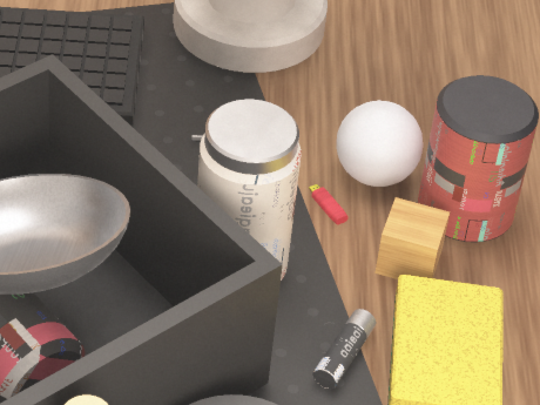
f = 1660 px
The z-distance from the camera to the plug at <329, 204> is 128 centimetres.
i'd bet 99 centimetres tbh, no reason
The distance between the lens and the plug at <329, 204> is 128 centimetres.
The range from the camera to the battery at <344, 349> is 116.5 centimetres.
